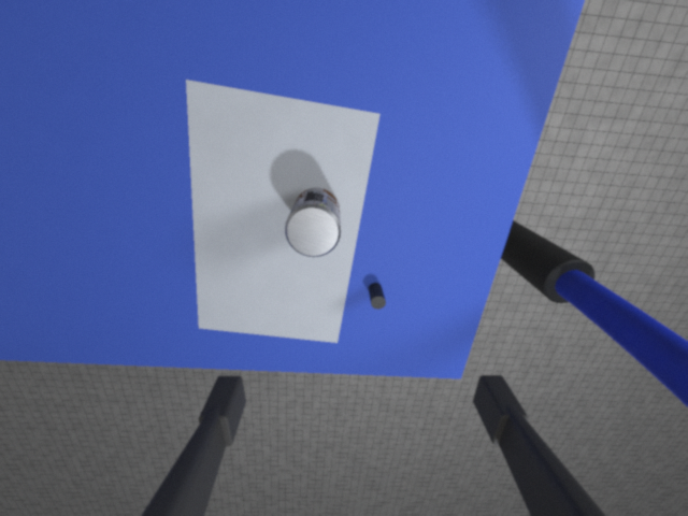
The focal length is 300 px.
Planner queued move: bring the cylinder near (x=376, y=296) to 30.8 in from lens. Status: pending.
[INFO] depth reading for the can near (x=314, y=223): 15.3 in.
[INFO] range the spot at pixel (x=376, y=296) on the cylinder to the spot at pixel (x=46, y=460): 100.2 in.
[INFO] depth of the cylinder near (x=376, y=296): 20.2 in.
